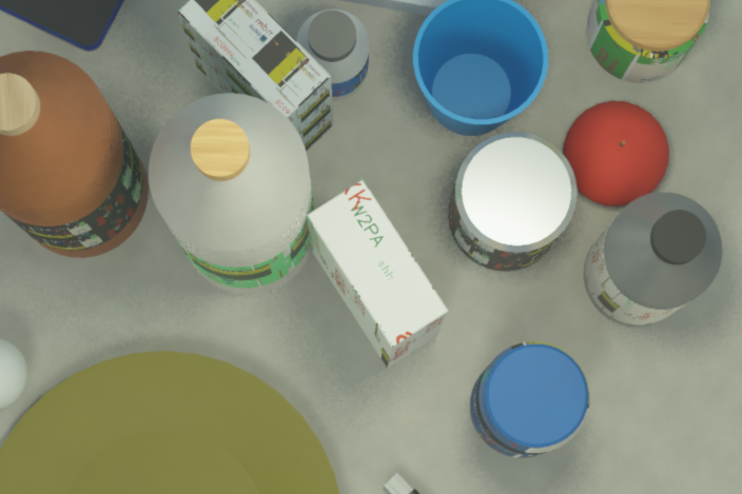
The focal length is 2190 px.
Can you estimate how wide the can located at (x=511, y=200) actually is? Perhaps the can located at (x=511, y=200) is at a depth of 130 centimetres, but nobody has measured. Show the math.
Depth ≈ 132.4 cm
Opposite edges: (459, 169), (561, 233)
Size in pixels = √((561 - 459)² + (233 - 169)²) = 120 px
True size = depth × size in pixels / focal length = 132.4 × 120 / 2190 = 7.3 cm
